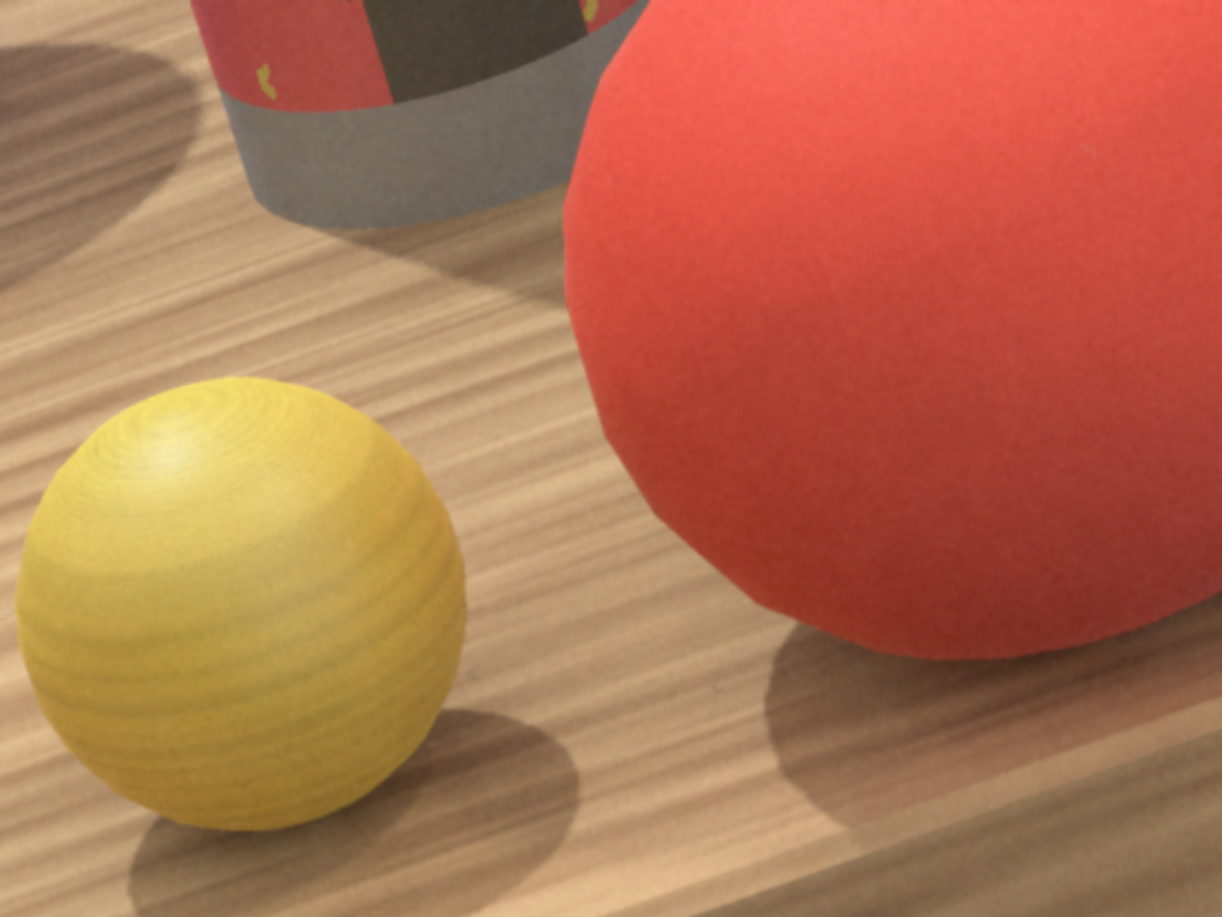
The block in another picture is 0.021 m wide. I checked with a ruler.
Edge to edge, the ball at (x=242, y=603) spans 0.042 m.
